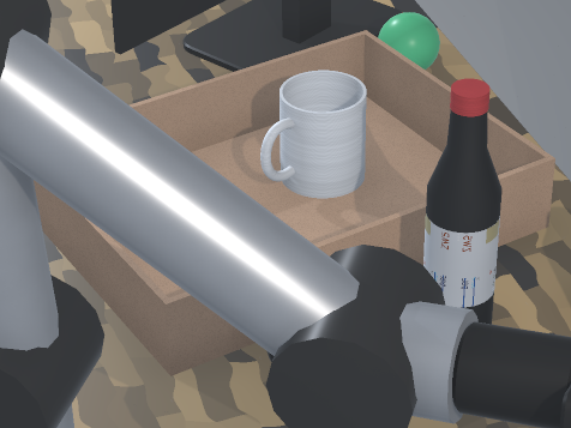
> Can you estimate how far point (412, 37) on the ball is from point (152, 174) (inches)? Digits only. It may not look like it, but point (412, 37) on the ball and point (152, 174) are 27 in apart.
27
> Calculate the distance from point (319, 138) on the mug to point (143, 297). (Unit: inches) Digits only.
9.5
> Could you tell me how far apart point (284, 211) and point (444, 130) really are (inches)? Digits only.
6.6
